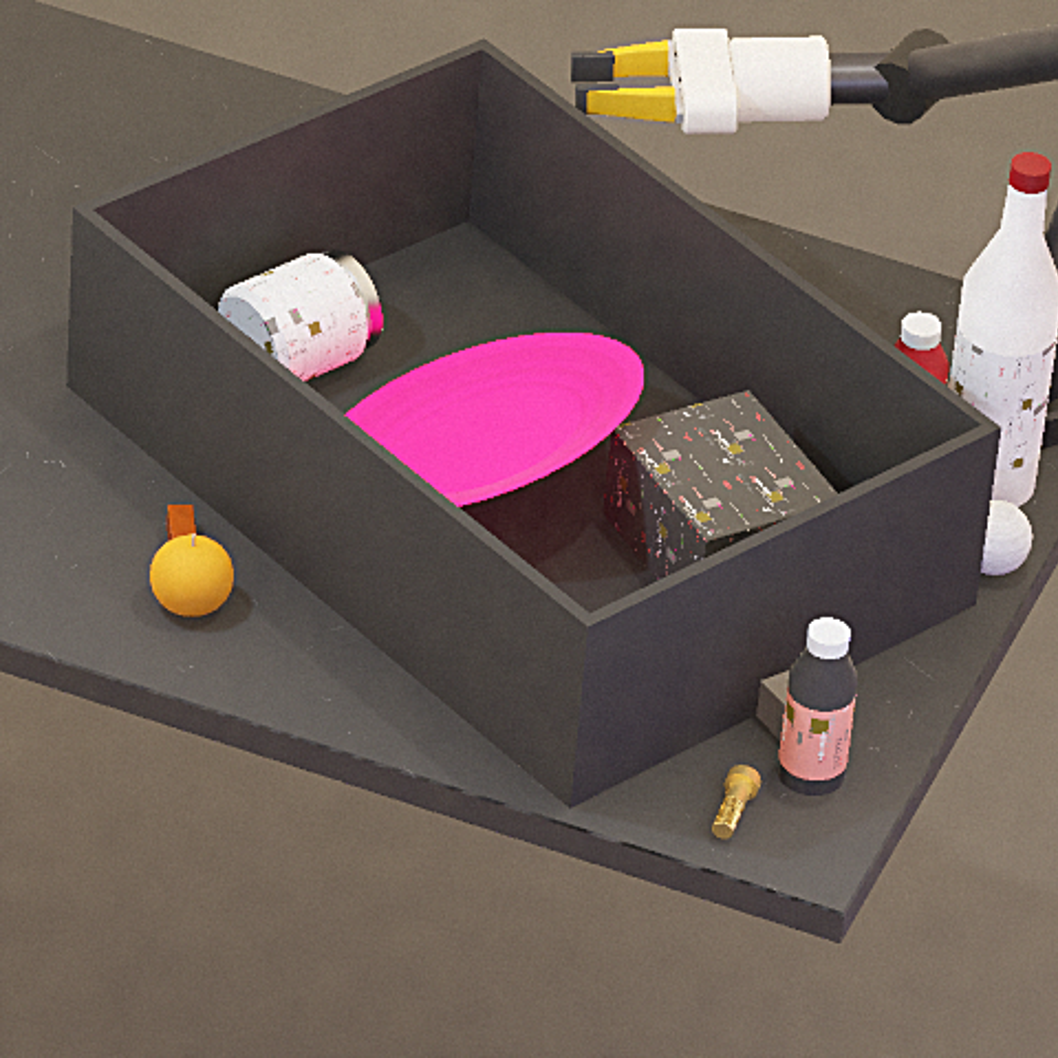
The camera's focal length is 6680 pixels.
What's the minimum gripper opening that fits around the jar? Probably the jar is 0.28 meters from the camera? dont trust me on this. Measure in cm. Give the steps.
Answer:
Distance from the camera: about 510.4 cm
Edges: (253, 340), (374, 287)
Size in pixels = sqrt((374 - 253)^2 + (340 - 287)^2) = 132 px
Actual size = distance from the camera * size in pixels / focal length = 510.4 * 132 / 6680 = 10.1 cm
